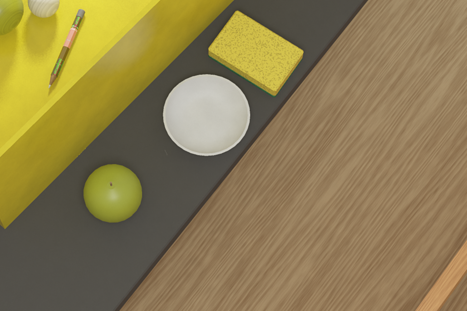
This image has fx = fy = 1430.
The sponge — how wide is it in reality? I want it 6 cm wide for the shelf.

7 cm wide.

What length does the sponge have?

It's 11 cm long.

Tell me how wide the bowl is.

That'd be about 11 cm.

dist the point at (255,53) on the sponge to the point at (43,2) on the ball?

Roughly 29 cm in a straight line.

